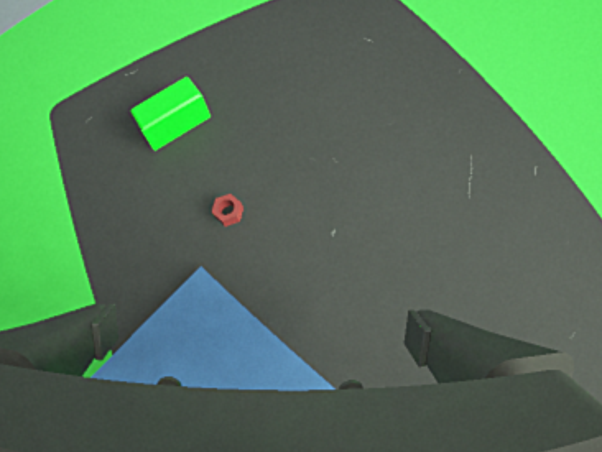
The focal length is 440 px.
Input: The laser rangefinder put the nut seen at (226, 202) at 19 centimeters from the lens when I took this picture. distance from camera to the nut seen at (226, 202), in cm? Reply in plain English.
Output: The depth is 19 centimeters.
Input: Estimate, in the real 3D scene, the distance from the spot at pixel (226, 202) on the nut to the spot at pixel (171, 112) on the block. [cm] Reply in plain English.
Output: 5.1 centimeters
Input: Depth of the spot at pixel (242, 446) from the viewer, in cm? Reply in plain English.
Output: Depth: 5.1 centimeters.
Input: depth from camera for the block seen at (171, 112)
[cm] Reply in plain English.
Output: Depth: 19.5 centimeters.
